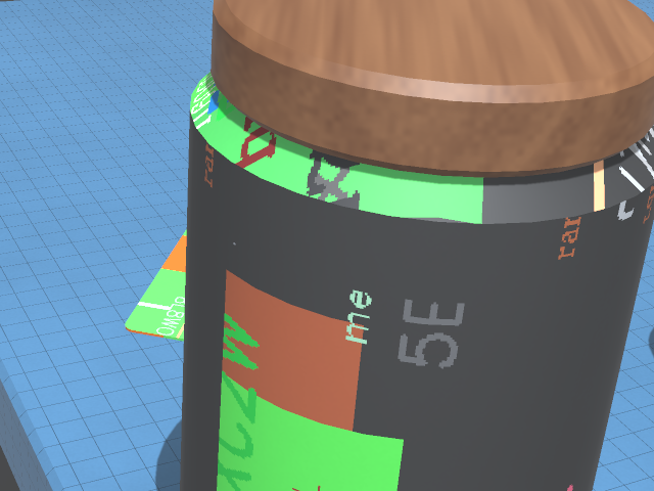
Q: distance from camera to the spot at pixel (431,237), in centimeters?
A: About 18.6 centimeters.
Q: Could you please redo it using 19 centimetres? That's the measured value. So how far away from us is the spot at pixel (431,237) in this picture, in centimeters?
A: 19 centimeters.
